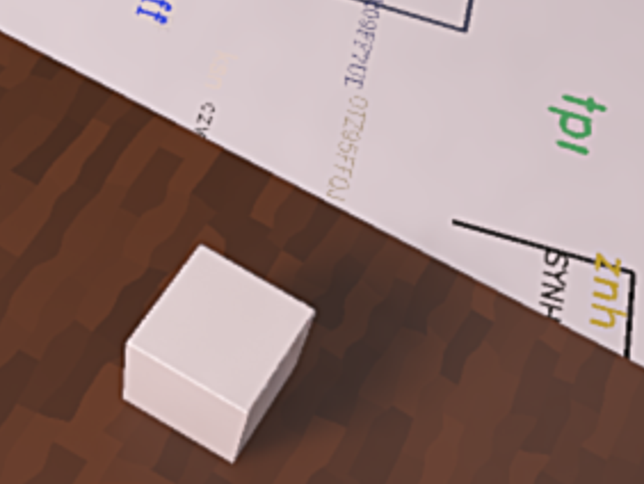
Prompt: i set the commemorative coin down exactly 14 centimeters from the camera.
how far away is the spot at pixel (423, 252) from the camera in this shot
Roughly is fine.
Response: about 36 centimeters

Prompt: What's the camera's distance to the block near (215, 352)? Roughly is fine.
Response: about 28 centimeters

